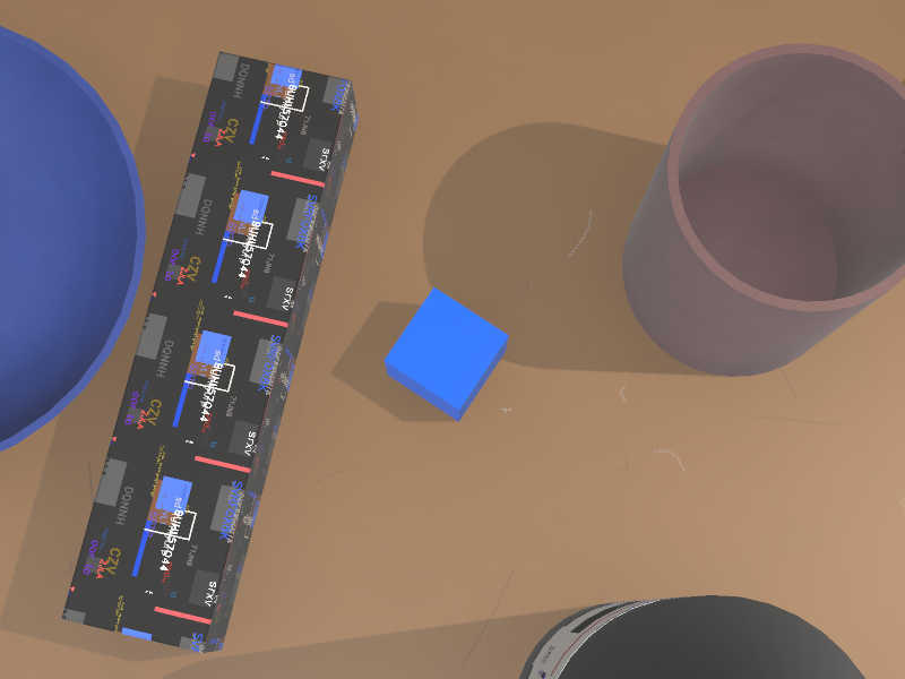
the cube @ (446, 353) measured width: 0.03 m
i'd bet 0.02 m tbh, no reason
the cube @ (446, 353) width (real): 0.03 m
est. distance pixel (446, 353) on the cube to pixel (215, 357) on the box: 0.08 m
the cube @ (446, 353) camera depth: 0.49 m
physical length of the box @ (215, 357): 0.2 m
